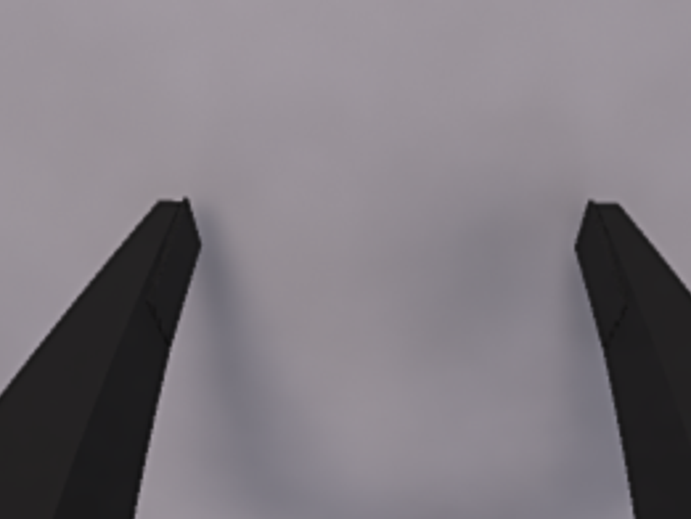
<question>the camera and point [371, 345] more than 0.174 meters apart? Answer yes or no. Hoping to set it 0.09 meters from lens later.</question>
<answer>no</answer>
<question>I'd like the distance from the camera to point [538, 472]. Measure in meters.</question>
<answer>0.176 meters</answer>
